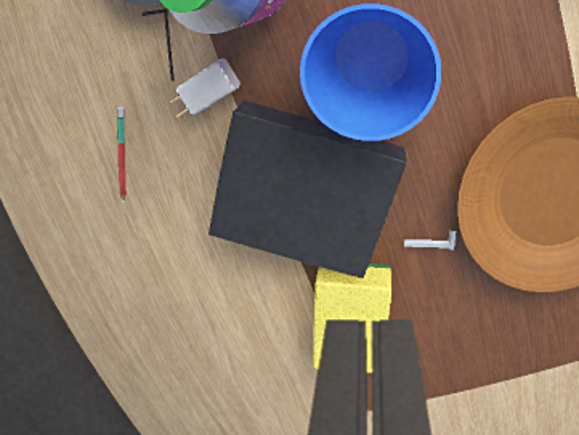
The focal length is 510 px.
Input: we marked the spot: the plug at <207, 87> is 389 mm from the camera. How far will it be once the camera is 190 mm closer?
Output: 199 mm
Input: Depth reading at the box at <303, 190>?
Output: ~398 mm
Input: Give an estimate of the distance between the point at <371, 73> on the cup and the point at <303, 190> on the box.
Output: ~106 mm
